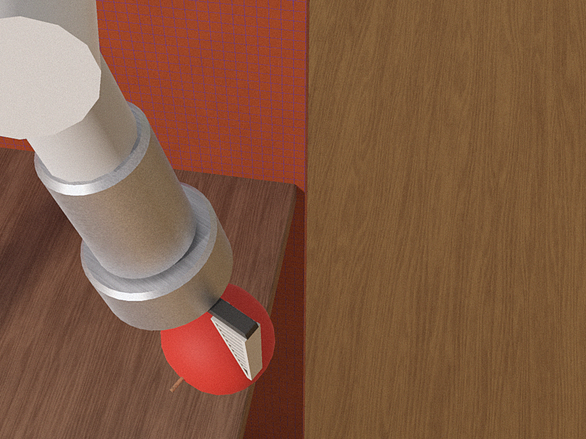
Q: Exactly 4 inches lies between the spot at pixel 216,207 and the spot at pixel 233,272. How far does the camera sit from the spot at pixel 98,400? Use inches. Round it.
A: 40
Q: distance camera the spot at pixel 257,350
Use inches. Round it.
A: 22
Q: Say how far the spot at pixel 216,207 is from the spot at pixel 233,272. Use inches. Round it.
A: 4
